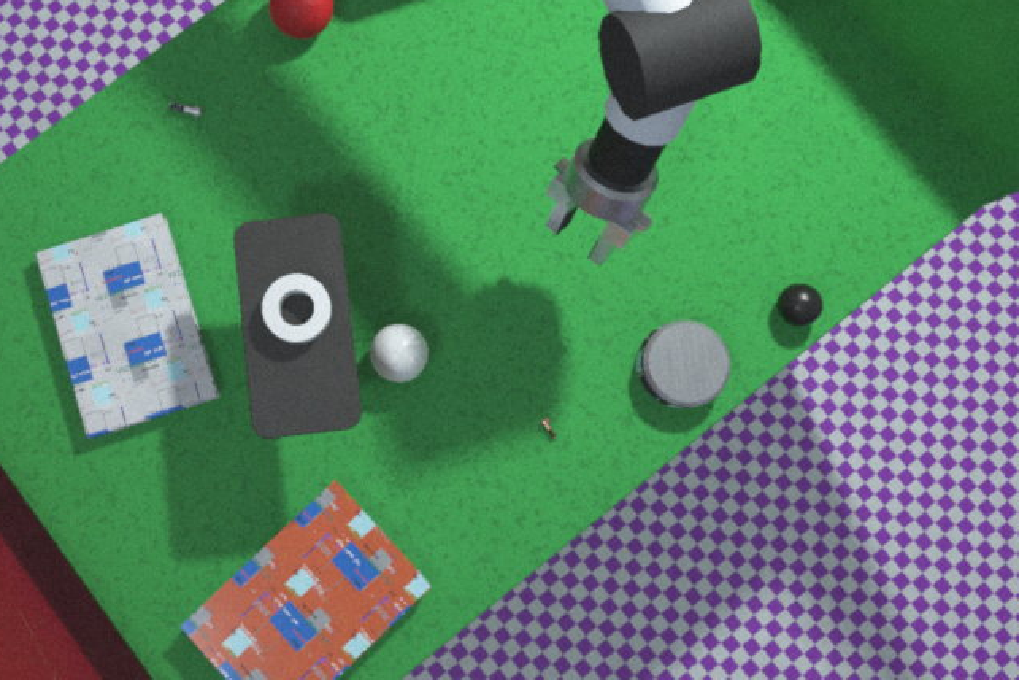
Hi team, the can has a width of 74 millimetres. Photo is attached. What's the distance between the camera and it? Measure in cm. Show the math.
Actual size = 7.4 cm, as given
Endpoints: (637, 363), (729, 363)
Apparent size = 729 - 637 = 92 px
Focal length ≈ 1010 px
Depth = focal length · actual size / apparent size = 1010 · 7.4 / 92 = 81.2 cm
